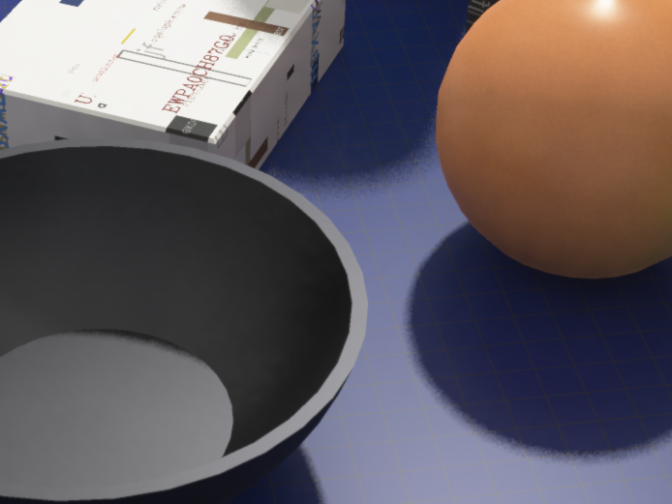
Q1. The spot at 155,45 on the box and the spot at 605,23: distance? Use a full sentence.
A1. The straight-line distance between the spot at 155,45 on the box and the spot at 605,23 is 11.4 cm.

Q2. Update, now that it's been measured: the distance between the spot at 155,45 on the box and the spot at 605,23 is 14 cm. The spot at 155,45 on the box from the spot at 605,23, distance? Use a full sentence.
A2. Taking depth into account, the spot at 155,45 on the box and the spot at 605,23 are 14 cm apart.

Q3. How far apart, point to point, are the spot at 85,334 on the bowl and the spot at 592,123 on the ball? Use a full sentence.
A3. The vector from the spot at 85,334 on the bowl to the spot at 592,123 on the ball has a length of 13.9 cm.

